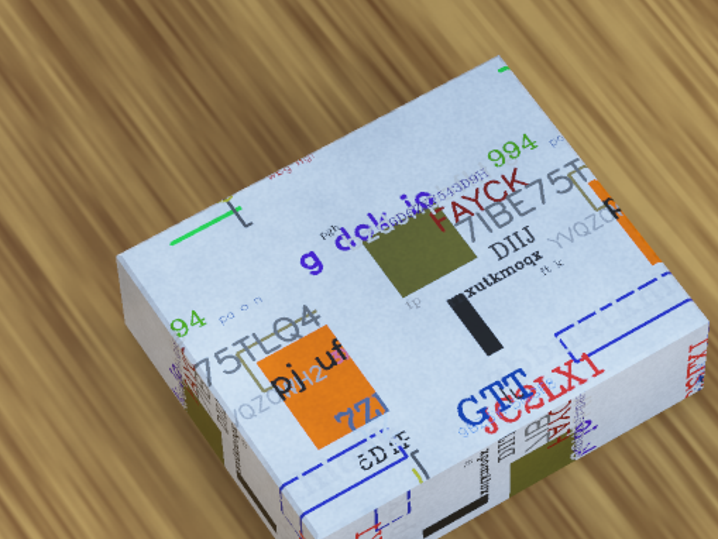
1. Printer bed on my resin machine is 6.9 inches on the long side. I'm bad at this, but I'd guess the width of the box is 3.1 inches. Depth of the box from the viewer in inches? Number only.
29.2
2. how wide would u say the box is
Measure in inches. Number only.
3.5
